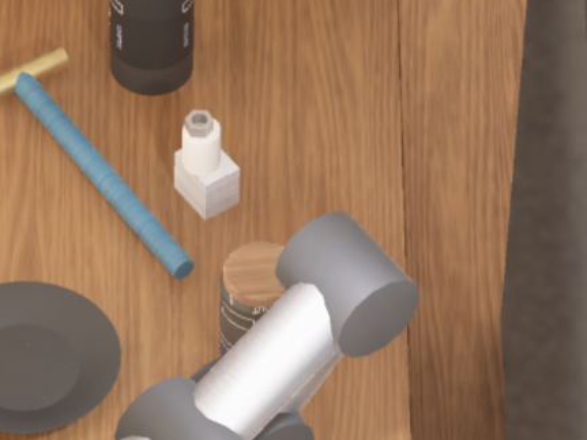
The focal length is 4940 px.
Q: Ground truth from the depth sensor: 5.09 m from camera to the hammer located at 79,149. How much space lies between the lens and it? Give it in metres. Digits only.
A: 5.09
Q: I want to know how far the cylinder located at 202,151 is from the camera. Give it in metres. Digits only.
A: 5
